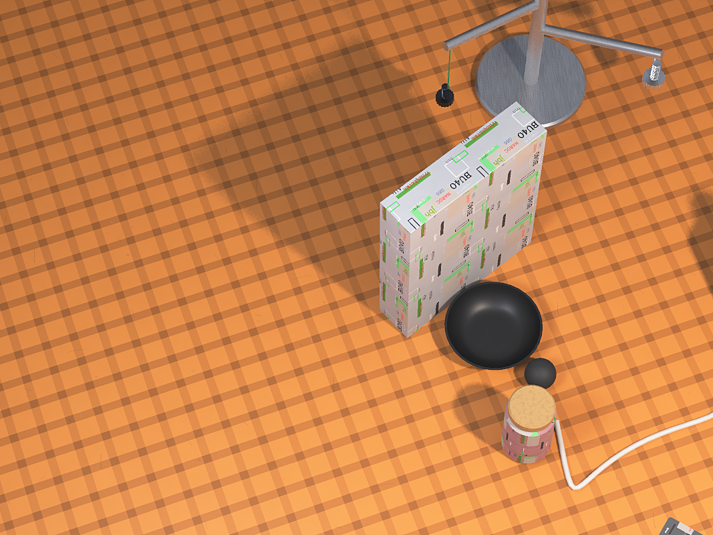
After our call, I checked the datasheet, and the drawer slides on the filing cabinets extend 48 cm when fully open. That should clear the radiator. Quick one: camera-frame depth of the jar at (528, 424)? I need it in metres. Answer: 2.35 m
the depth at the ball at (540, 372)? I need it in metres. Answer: 2.46 m
